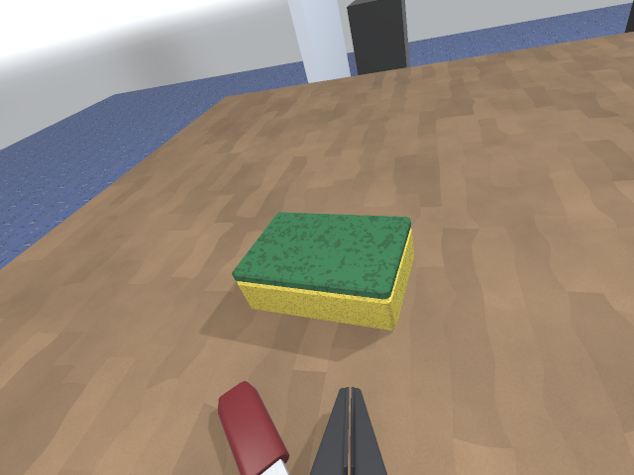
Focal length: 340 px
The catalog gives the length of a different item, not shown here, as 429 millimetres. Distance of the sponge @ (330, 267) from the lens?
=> Around 168 millimetres
